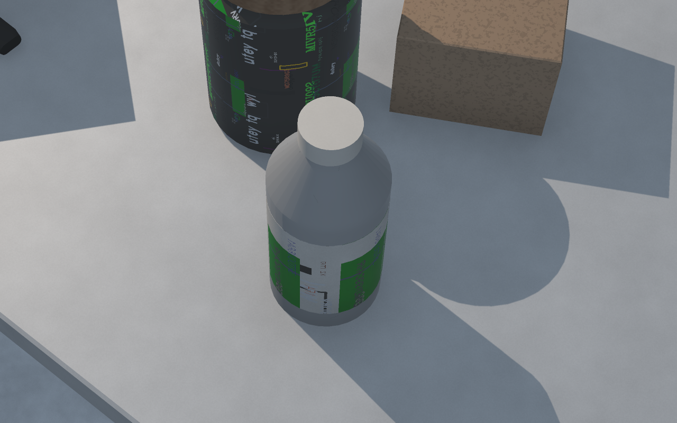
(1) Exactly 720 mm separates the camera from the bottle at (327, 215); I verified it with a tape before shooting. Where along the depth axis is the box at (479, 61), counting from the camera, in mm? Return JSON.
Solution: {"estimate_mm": 857}
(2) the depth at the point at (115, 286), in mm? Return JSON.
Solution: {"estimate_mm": 842}
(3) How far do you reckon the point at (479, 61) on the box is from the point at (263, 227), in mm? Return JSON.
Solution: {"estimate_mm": 188}
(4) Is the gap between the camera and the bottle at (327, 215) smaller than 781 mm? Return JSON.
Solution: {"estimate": true}
